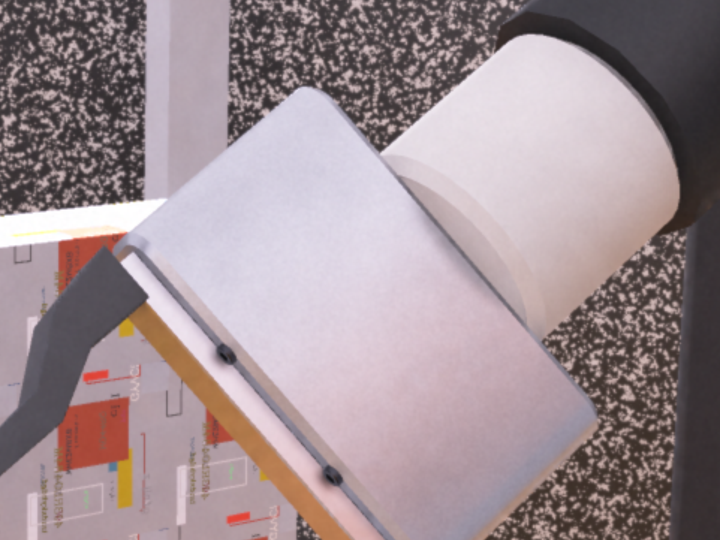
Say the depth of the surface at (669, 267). 155.1 in
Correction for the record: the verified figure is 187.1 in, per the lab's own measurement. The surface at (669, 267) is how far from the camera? 187.1 in
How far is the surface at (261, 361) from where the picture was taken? 26.5 in
